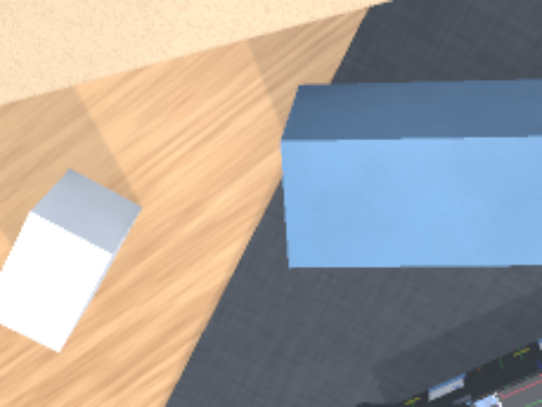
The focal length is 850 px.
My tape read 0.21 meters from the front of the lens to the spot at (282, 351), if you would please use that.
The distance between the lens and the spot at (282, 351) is 0.21 meters.
